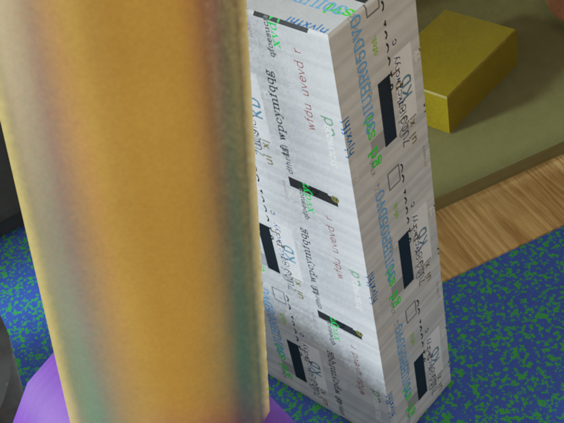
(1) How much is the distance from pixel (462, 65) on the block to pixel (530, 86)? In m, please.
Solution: 0.039 m
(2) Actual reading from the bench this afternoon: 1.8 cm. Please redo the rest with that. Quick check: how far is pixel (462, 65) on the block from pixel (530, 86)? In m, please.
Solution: 0.018 m
